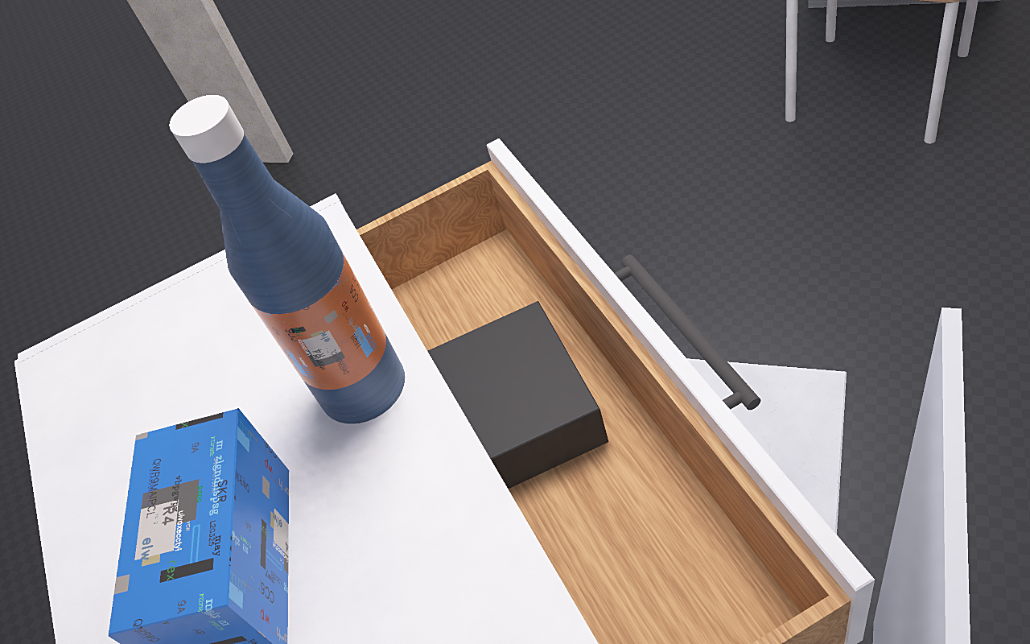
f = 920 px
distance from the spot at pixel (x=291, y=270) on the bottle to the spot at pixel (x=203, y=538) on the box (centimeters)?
14.7cm

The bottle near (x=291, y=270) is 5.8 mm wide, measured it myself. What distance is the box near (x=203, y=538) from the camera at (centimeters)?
48.2cm

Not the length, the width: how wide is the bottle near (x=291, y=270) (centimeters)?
About 5.8cm, going by the photo. Is 5.8 mm a typo?

